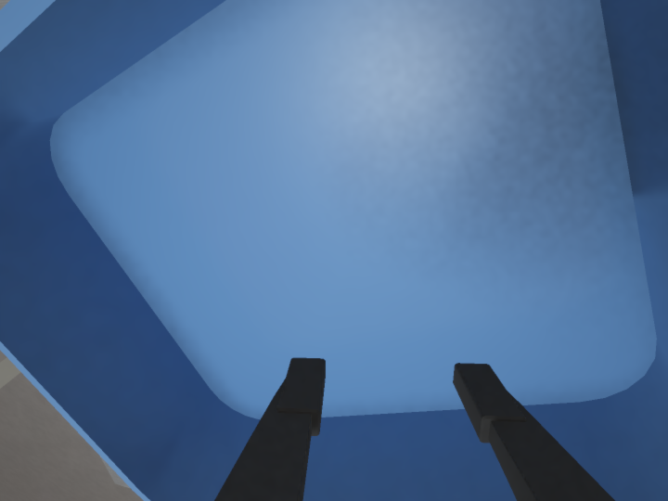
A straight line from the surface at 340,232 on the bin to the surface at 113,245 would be 6.5 in long.
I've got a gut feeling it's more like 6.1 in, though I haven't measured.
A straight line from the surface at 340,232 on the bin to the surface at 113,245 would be 6.5 in long.
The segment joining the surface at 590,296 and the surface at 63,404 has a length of 11.5 in.
